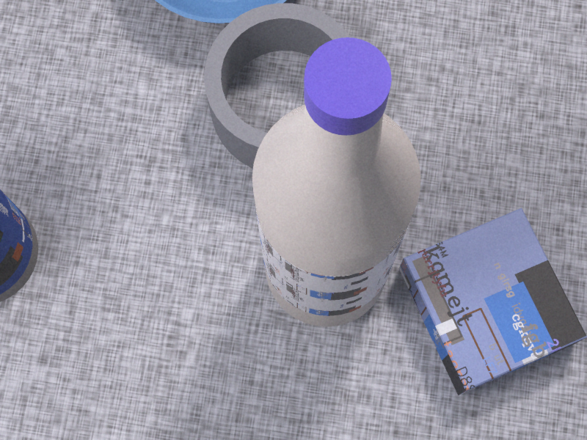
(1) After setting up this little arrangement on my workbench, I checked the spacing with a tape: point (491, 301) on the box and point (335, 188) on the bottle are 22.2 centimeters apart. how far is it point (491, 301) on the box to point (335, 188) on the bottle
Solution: 22.2 centimeters
